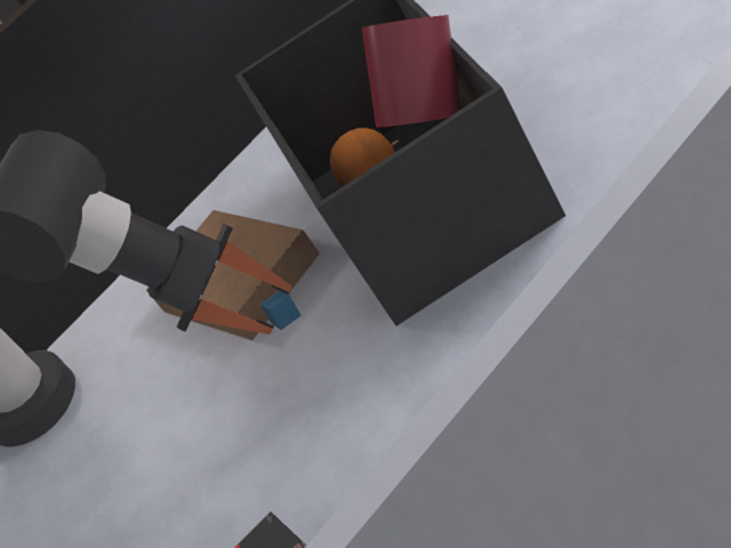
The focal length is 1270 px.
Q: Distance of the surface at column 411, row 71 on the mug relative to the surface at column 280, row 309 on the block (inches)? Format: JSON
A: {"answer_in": 10.2}
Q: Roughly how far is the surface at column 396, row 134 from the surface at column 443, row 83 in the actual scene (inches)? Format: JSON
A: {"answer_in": 9.9}
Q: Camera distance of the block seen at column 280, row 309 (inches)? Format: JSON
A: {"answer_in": 46.4}
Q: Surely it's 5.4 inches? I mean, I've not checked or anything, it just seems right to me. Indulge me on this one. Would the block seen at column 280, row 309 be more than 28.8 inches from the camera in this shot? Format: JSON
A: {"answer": true}
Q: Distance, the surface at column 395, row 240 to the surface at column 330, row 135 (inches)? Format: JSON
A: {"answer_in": 11.7}
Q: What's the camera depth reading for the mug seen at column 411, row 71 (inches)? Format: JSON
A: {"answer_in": 47.7}
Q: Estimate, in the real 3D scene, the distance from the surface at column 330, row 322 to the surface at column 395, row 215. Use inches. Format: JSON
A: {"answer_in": 6.8}
